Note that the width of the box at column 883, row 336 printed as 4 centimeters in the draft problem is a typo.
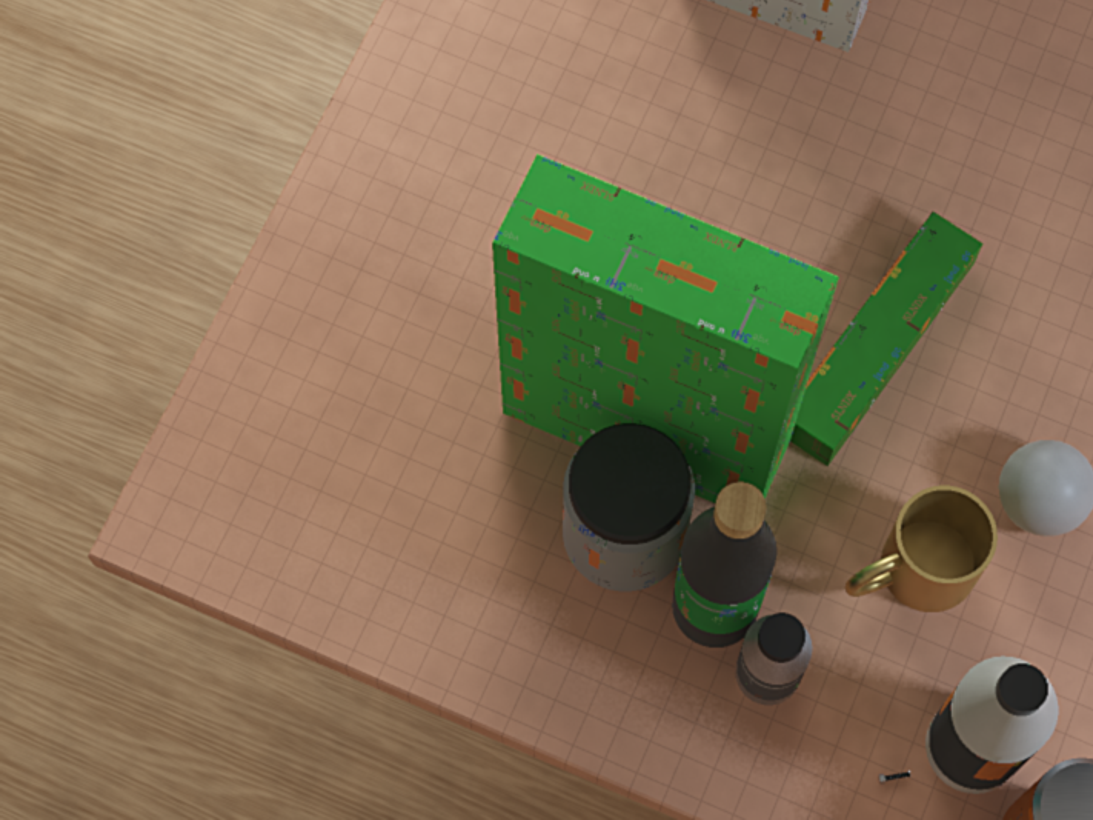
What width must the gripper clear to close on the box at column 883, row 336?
About 5 centimeters
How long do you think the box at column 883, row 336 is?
About 20 centimeters
